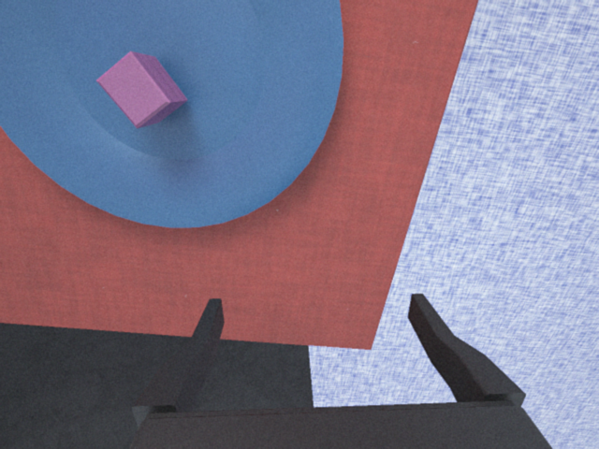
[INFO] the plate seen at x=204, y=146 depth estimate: 19cm
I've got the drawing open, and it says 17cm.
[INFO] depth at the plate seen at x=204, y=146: 17cm
